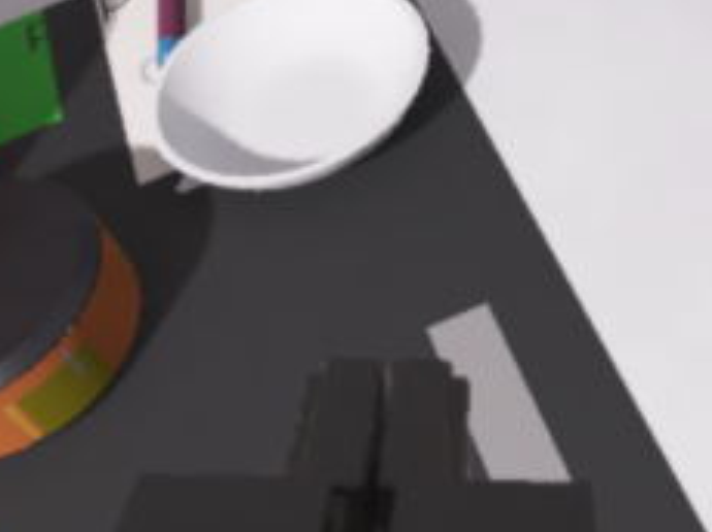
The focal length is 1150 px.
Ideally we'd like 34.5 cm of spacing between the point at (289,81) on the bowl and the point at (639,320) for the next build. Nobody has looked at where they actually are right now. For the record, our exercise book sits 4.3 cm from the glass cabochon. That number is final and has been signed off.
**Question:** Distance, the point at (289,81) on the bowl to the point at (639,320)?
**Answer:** 15.9 cm

